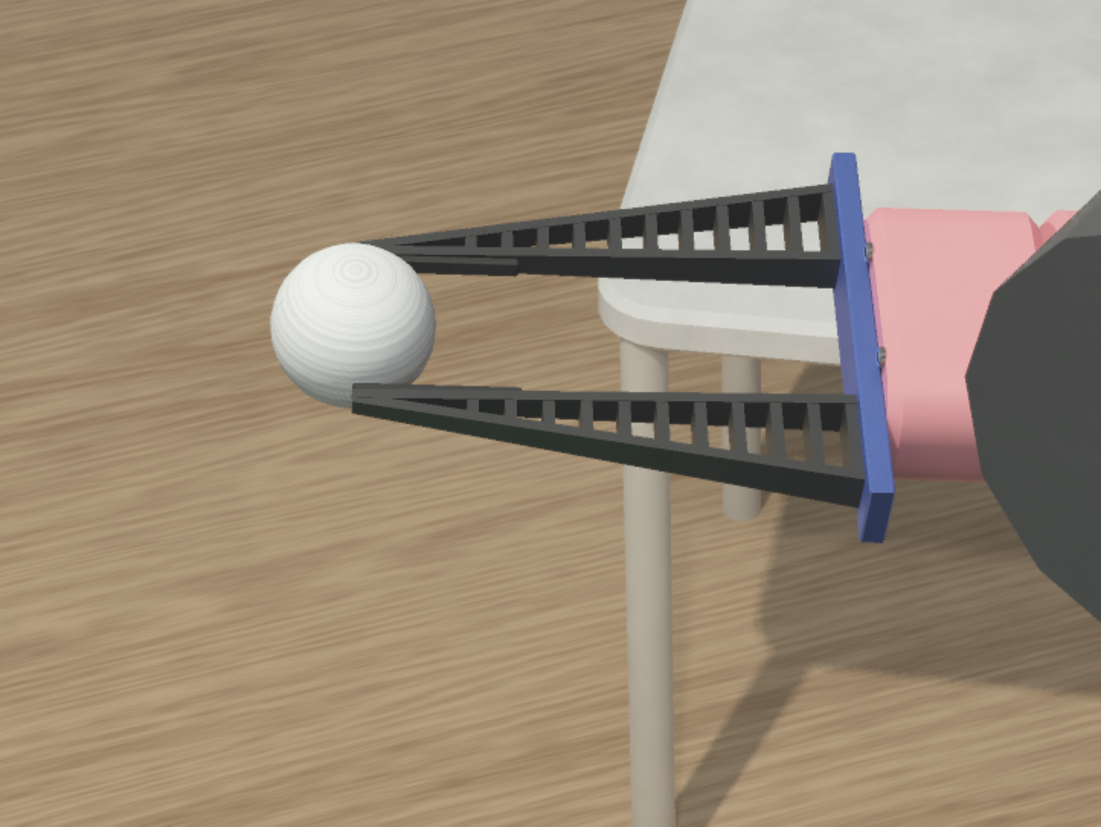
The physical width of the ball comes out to 3.9 centimeters.
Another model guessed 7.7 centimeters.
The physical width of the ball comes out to 3.9 centimeters.
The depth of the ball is 81.3 centimeters.
